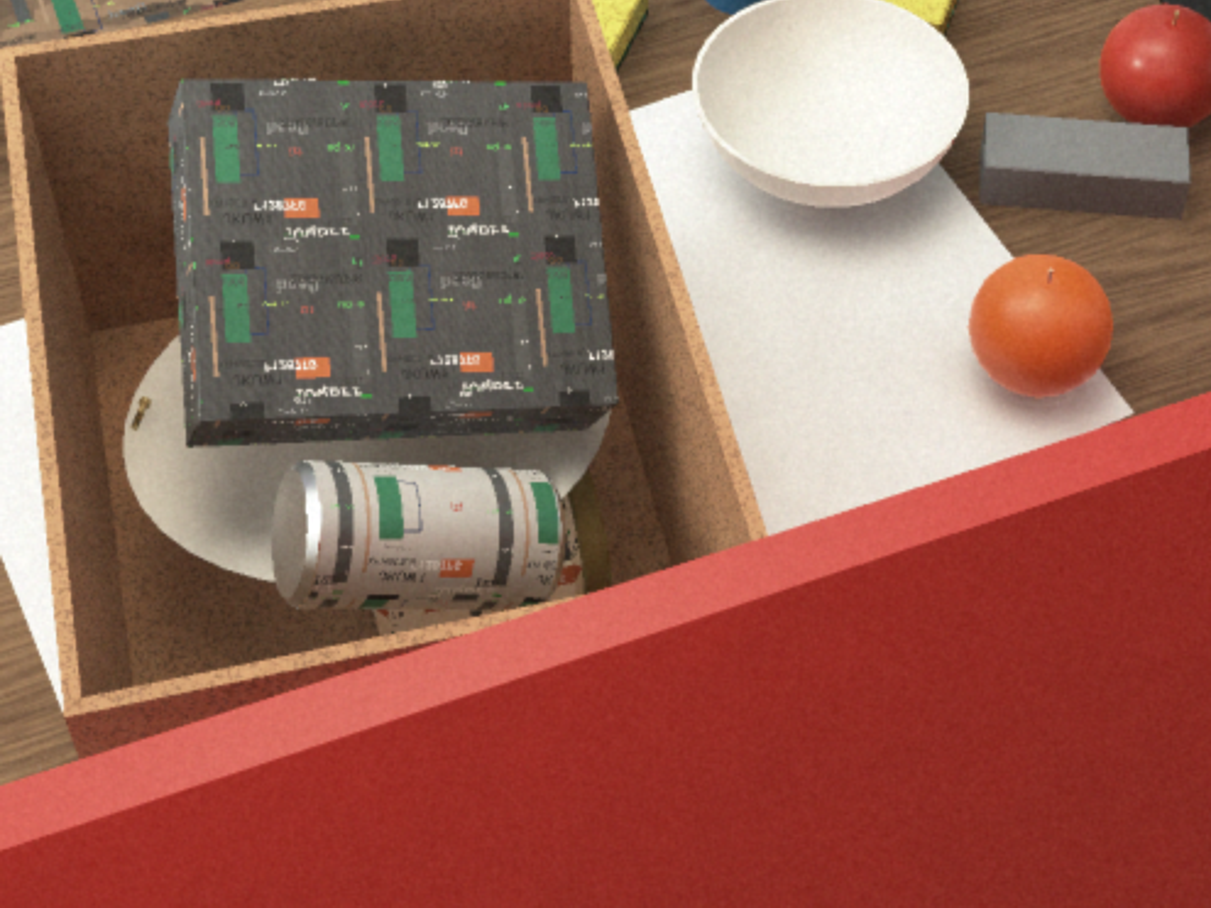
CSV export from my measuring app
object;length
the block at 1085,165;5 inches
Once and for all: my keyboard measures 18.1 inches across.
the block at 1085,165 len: 5 inches
